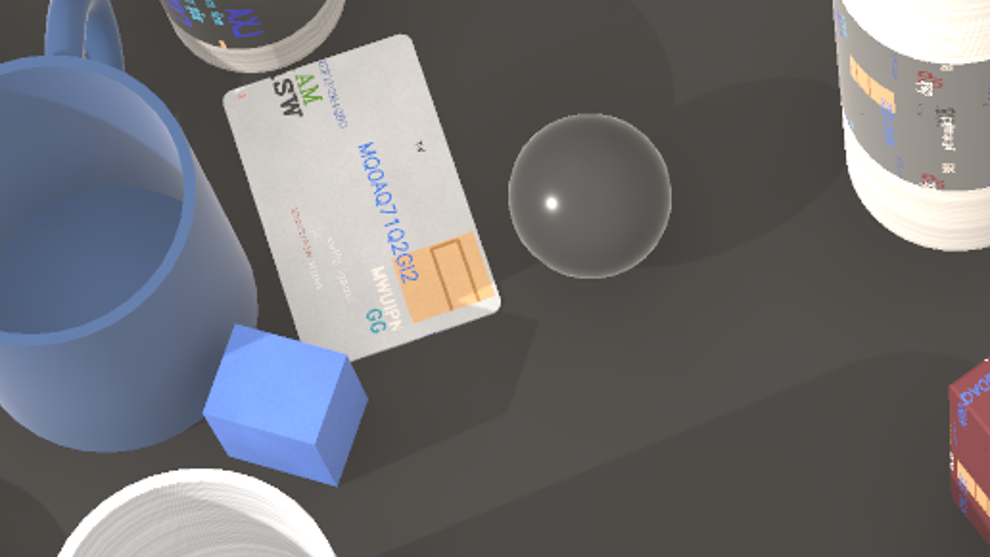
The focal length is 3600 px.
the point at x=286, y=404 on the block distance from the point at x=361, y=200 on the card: 7.8 centimetres
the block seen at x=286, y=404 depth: 92.1 centimetres
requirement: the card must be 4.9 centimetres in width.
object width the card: 5.3 centimetres
